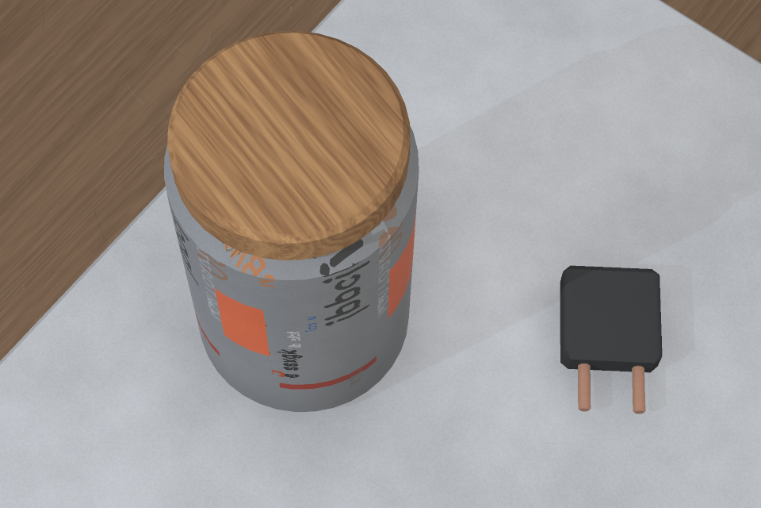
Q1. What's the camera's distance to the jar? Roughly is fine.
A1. ~44 centimeters

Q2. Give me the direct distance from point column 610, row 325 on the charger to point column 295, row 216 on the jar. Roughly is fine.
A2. ~16 centimeters

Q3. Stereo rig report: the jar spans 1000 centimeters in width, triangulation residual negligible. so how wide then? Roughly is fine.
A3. About 7 centimeters, going by the photo. Is 1000 centimeters a typo?

